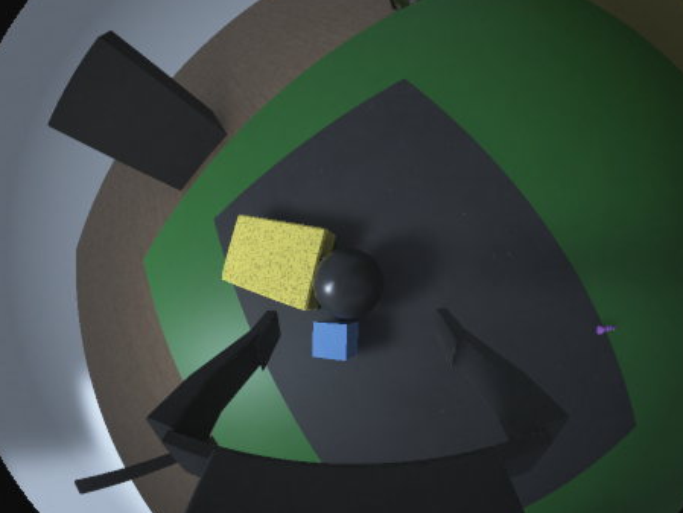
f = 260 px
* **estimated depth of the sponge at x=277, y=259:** 0.234 m
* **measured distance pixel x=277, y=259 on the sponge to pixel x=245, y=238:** 0.049 m
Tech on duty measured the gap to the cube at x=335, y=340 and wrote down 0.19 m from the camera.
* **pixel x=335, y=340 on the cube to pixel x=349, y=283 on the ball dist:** 0.051 m
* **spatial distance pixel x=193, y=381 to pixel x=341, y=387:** 0.162 m
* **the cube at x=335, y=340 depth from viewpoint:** 0.19 m
